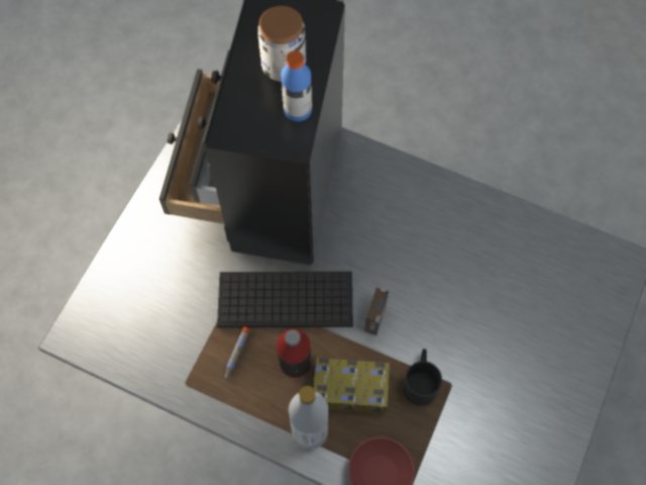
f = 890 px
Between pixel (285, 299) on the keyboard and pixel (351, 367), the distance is 0.23 m.
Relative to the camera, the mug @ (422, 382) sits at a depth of 1.92 m.
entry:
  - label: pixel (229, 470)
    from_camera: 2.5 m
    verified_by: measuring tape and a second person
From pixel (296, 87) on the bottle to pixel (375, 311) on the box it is 0.55 m.
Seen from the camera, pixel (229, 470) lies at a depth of 2.5 m.
